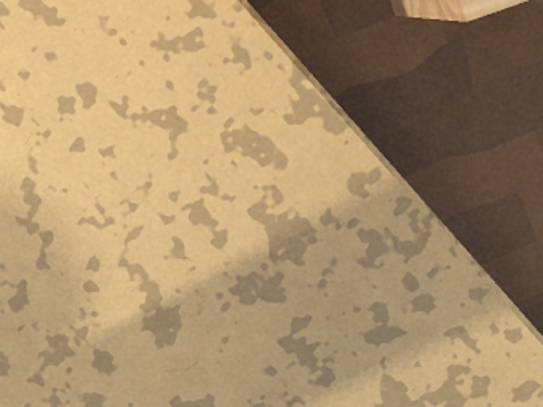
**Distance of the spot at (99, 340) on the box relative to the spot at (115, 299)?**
6 mm

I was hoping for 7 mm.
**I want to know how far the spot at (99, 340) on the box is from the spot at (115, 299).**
6 mm

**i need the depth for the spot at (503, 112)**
146 mm

